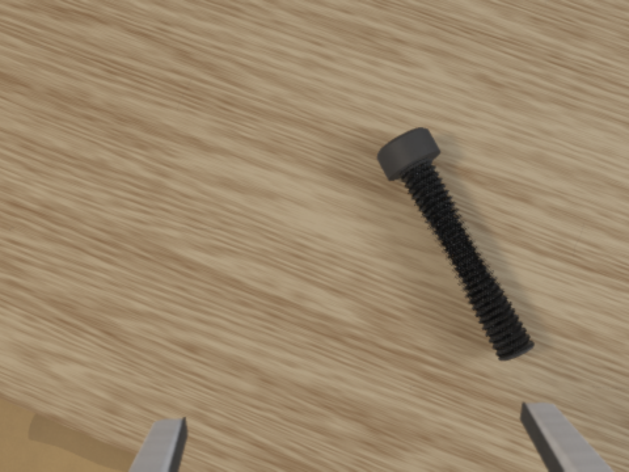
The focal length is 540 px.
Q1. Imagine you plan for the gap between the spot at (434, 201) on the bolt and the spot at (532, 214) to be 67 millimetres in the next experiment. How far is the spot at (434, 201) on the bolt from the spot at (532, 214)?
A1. 63 millimetres

